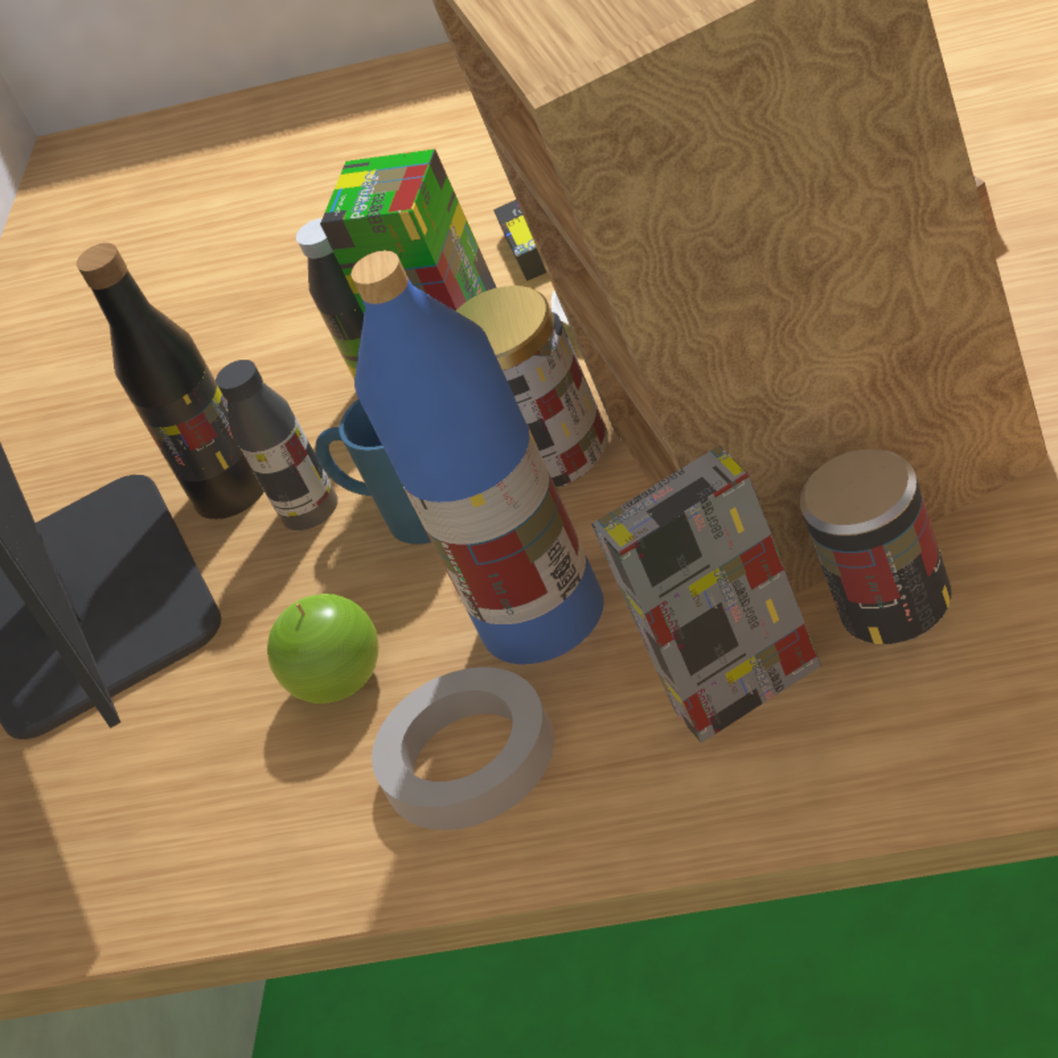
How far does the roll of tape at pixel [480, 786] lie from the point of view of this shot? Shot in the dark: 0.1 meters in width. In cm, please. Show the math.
Physical size ≈ 11.3 cm
Edge pixels: (382, 788), (542, 708)
Size in the image = √((542 - 382)² + (788 - 708)²) = 179 px
Focal length ≈ 2560 px
Depth = focal length · physical size / size in the image = 2560 · 11.3 / 179 = 161.6 cm
